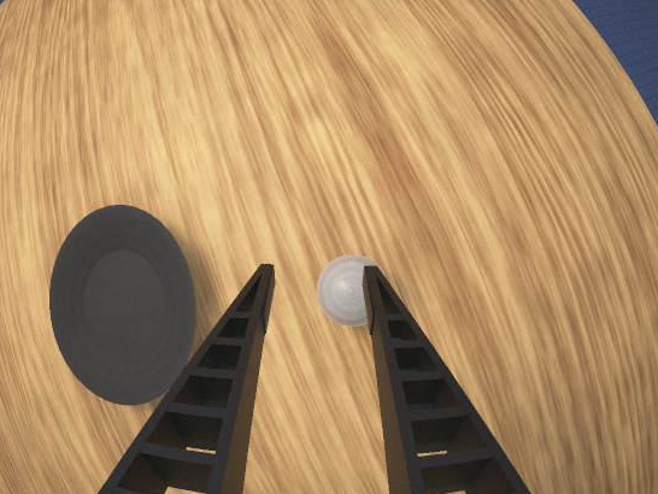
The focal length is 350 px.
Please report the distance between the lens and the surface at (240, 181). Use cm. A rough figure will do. Looks like 25 centimeters.
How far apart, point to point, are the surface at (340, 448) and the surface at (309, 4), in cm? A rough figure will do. I get 36 centimeters.
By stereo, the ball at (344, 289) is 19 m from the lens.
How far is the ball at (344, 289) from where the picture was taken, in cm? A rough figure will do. I think there's been a mix-up: it looks like 19 centimeters, not 19 m.
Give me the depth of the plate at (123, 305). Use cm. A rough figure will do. 24 centimeters from the camera.
